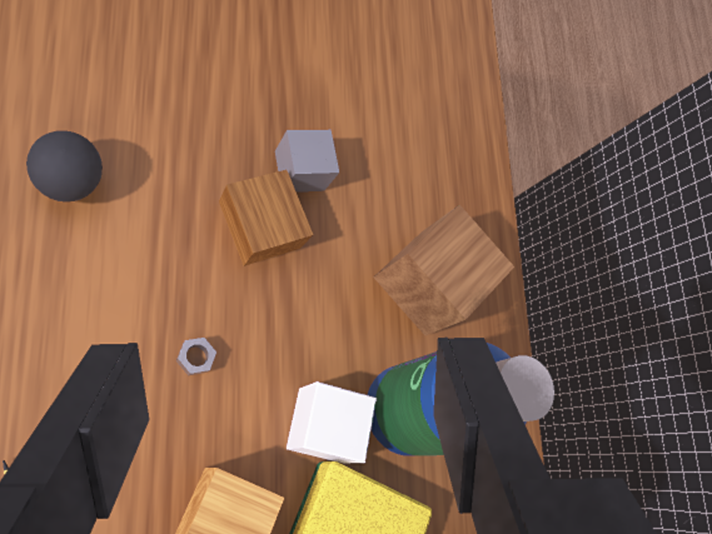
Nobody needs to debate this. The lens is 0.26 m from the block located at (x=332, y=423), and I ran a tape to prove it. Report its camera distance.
0.26 m
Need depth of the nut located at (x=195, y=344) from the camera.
0.268 m
